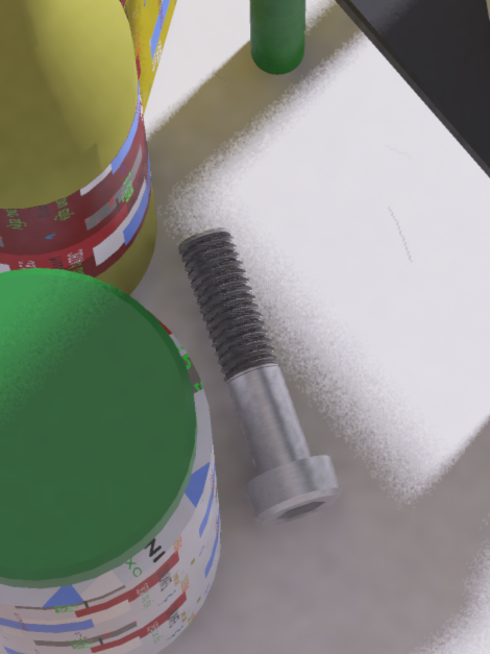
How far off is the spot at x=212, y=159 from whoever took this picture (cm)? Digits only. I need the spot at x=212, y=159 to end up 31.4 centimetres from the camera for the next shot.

80.3

